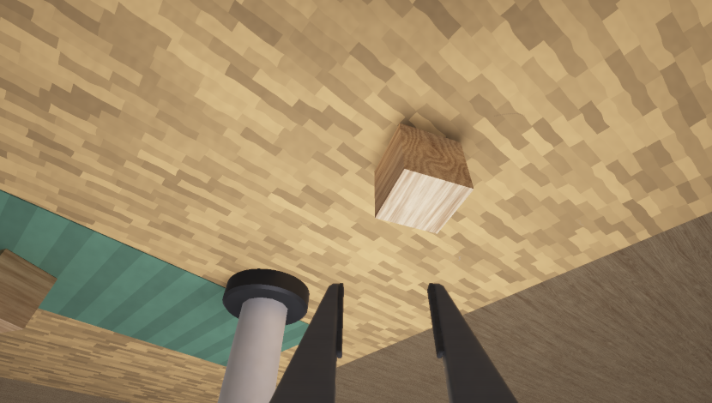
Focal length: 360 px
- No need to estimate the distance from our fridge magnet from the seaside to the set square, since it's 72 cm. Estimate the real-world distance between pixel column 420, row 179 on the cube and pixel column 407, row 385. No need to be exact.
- 263 cm.
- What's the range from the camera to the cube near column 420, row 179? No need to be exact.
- 21 cm.
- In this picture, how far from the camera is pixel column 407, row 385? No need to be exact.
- 249 cm.
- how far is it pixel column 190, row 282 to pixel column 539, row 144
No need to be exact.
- 36 cm.
